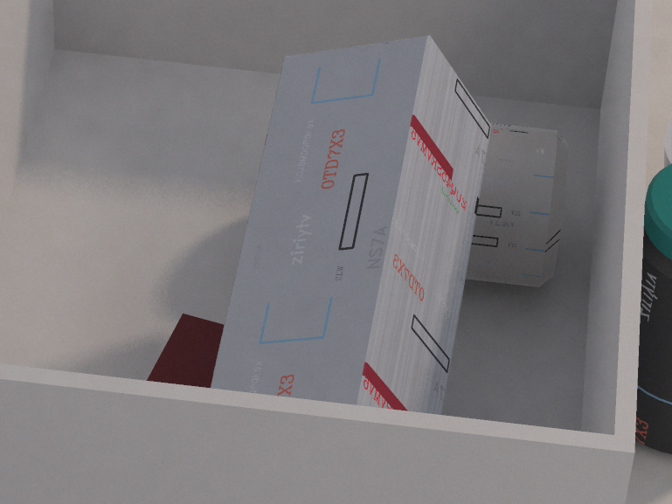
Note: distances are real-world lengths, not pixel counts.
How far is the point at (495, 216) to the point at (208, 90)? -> roughly 21 centimeters
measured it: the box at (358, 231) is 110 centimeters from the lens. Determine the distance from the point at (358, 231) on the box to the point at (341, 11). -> 28.2 centimeters
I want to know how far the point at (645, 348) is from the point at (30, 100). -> Straight line: 35.8 centimeters.
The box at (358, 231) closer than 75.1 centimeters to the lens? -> Nope.
